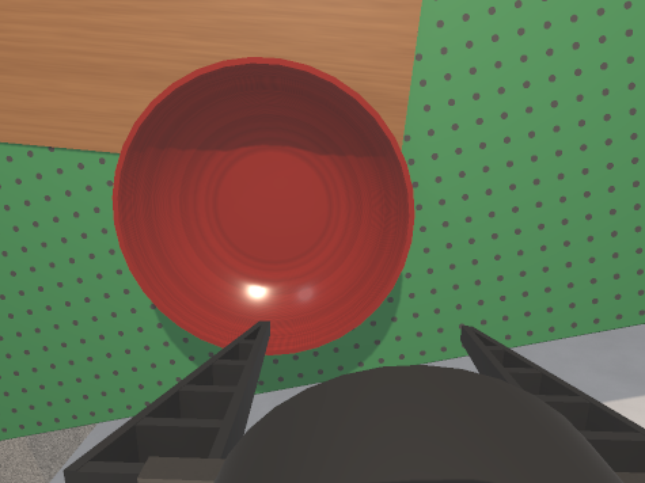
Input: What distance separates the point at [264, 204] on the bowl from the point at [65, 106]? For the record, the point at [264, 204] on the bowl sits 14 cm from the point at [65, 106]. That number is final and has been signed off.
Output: 14 cm
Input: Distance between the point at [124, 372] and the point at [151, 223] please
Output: 13.3 cm
